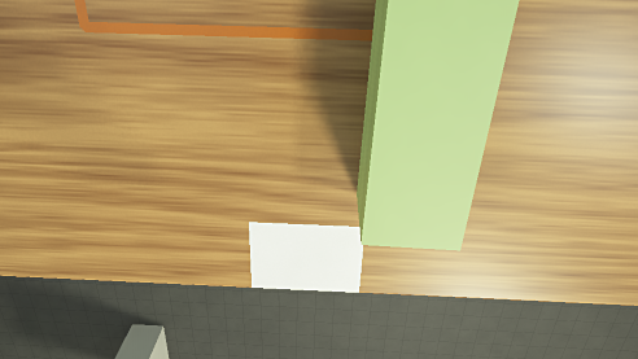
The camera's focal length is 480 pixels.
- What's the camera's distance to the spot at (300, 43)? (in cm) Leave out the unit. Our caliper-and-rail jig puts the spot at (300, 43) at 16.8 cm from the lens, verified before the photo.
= 16.8
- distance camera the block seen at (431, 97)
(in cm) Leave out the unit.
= 13.9
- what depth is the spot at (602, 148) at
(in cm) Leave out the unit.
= 18.3
